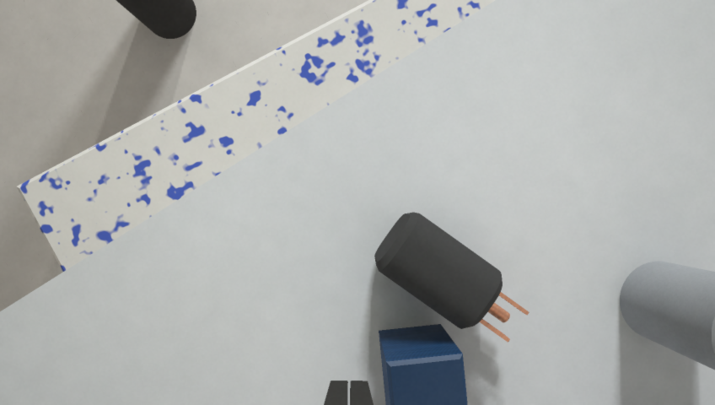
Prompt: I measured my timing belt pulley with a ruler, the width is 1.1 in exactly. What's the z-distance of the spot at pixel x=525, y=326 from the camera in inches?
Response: 8.4 in

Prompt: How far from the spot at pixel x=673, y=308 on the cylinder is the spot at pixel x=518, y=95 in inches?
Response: 4.1 in

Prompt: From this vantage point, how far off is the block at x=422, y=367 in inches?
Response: 6.7 in

